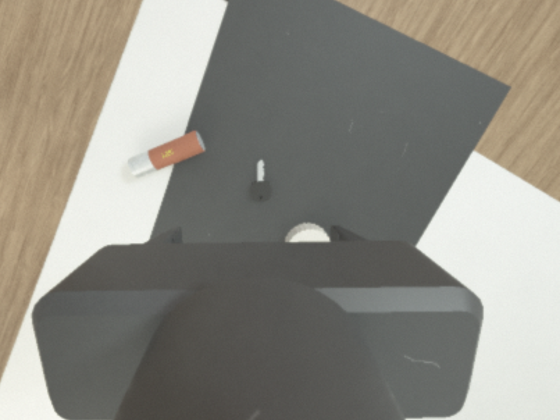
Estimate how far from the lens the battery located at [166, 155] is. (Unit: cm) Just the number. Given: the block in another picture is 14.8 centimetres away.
26.1

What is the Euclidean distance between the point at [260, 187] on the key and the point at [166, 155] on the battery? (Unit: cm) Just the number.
9.7

